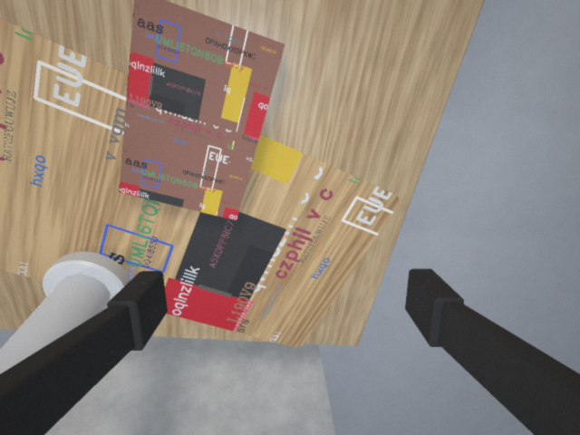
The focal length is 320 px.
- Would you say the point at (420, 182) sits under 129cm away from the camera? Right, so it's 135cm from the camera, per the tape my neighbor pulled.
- No.
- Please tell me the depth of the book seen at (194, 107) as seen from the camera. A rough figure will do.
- 31cm from the camera.
